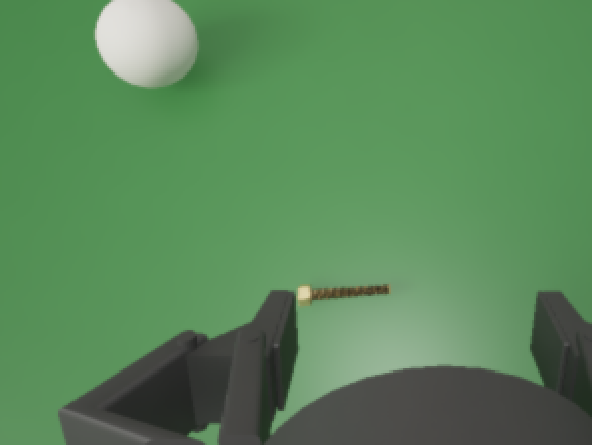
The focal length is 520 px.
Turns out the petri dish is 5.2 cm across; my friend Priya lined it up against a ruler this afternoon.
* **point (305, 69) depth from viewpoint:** 25.9 cm
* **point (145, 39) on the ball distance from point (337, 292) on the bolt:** 13.6 cm
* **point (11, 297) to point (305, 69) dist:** 16 cm
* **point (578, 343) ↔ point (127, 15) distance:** 21.6 cm
